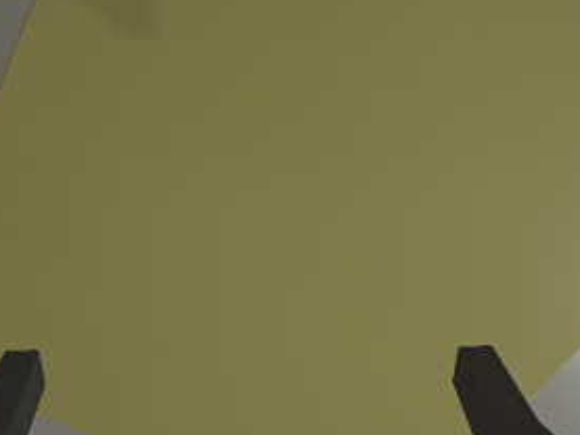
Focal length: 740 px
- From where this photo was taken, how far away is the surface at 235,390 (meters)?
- approx. 0.251m
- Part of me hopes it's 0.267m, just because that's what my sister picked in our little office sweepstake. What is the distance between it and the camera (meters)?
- approx. 0.251m
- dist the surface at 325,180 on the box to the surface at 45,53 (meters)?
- approx. 0.086m
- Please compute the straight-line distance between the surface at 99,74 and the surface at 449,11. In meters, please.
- approx. 0.094m
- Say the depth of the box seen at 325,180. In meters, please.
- approx. 0.219m
